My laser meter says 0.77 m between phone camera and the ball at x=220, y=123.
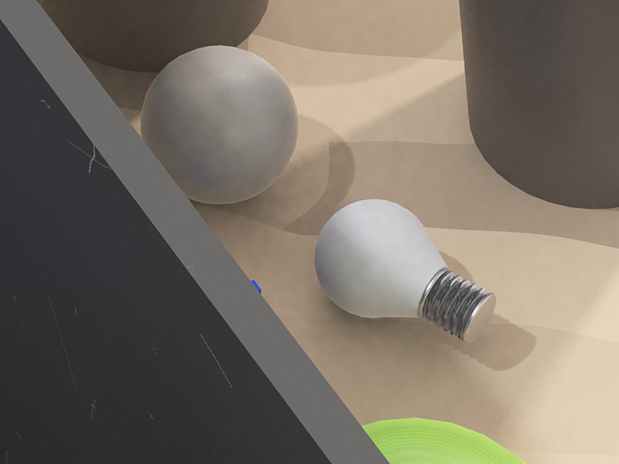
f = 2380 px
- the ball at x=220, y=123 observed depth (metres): 0.77
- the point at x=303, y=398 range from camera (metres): 0.408
